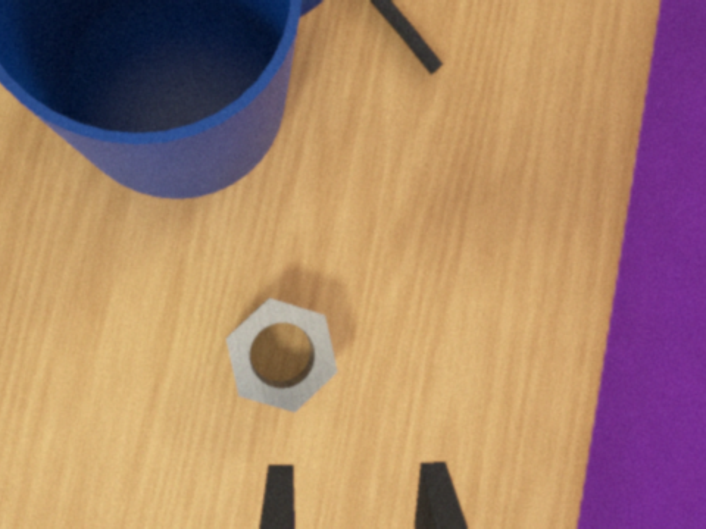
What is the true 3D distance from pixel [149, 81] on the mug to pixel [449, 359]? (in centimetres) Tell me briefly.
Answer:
Looks like 17 cm.
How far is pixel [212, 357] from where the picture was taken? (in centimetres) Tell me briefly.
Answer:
Roughly 23.9 cm from the viewpoint.
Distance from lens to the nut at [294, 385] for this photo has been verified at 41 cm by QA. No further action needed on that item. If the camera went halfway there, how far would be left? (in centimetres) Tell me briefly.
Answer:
That comes to 20.5 cm.
